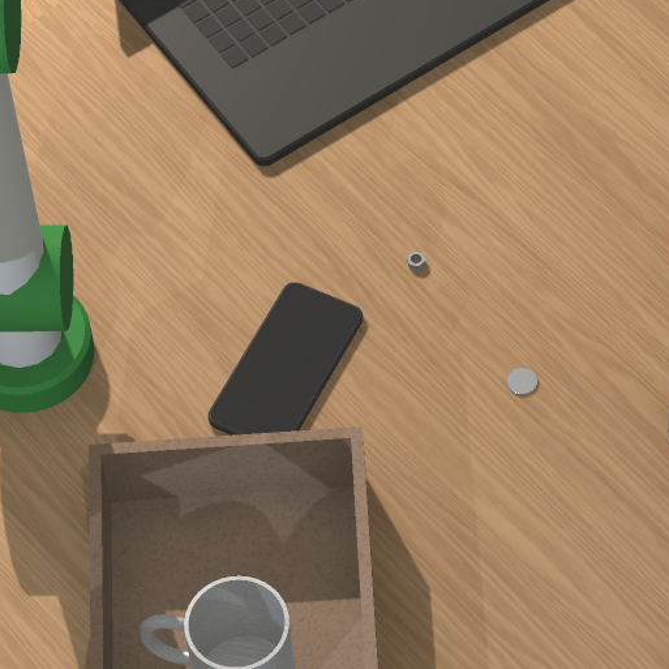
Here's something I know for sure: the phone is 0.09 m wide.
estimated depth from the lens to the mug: 3.11 m
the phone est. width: 0.09 m
